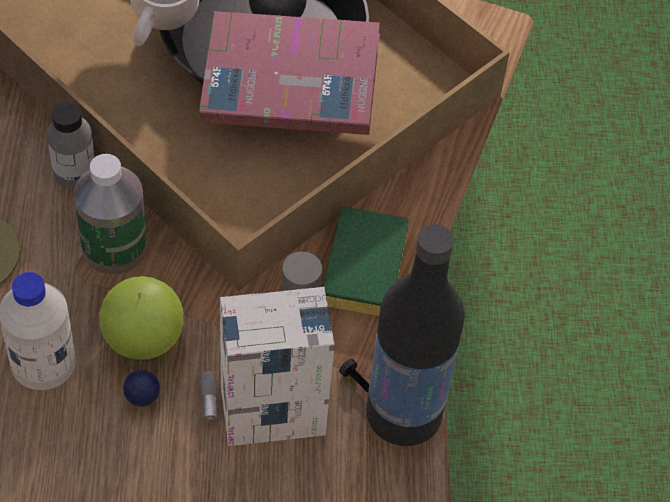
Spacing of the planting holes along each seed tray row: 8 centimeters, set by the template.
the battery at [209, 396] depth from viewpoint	155 centimeters
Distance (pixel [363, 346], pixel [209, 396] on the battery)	17 centimeters
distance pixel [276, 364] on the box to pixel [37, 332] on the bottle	23 centimeters
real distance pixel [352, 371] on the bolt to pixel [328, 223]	19 centimeters
